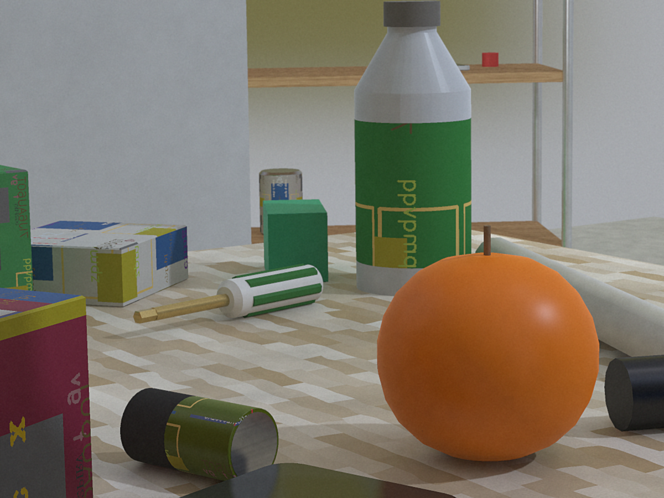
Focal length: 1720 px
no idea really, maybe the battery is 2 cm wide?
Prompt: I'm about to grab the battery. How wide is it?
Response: approx. 2.6 cm

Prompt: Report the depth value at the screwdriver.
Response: approx. 84.2 cm

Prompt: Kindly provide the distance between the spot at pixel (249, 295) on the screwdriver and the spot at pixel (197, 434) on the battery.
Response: approx. 27.6 cm

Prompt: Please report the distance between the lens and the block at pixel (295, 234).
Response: approx. 94 cm

